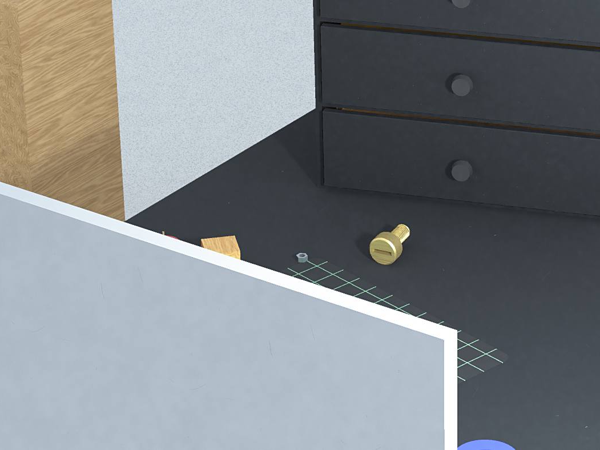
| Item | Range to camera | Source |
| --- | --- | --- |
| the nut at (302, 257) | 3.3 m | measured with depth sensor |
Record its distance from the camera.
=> 3.3 m.
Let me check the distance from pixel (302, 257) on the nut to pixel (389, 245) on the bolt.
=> 0.11 m.
